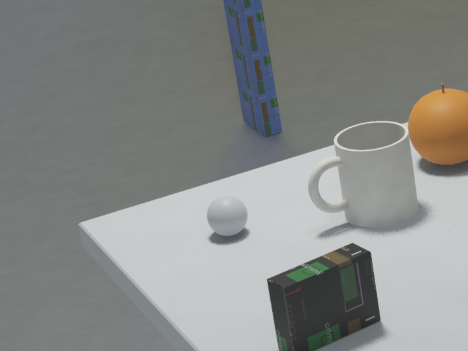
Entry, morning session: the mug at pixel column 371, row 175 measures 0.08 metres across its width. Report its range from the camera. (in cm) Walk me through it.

Real span ~ 8.0 cm (given)
Opposite edges: (308, 183), (412, 169)
Span in pixels = sqrt((412 - 308)**2 + (183 - 169)**2) = 105 px
Focal length ~ 2030 px
Distance from the camera = focal length * real span / span in pixels = 2030 * 8.0 / 105 = 154.7 cm
